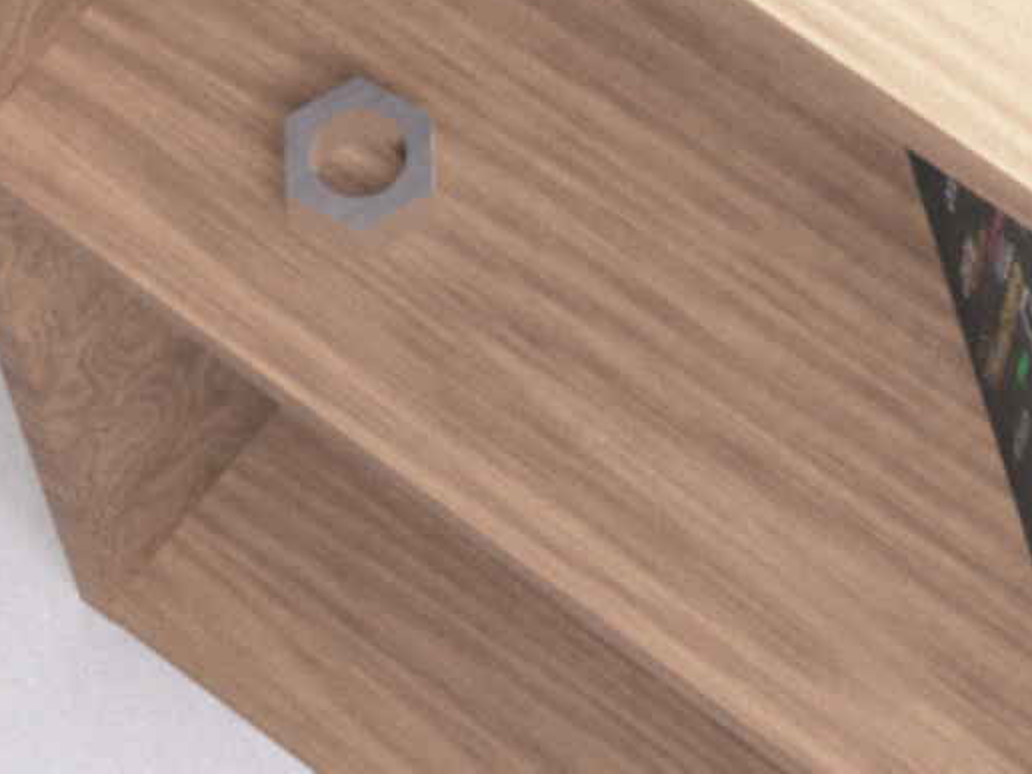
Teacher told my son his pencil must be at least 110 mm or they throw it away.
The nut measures 25 mm across.
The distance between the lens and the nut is 751 mm.
